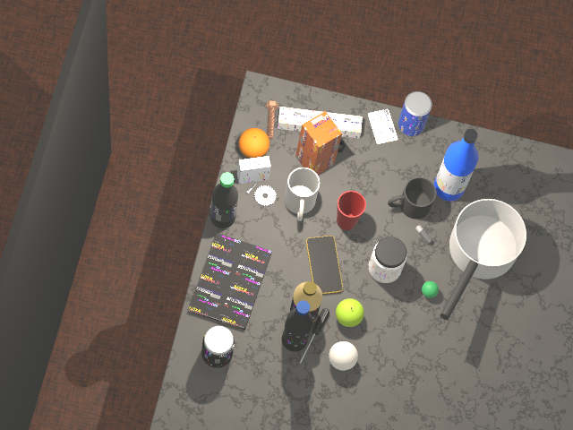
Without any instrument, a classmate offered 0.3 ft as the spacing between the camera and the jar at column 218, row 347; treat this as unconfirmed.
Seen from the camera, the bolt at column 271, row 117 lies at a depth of 13.8 ft.
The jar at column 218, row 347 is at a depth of 12.8 ft.
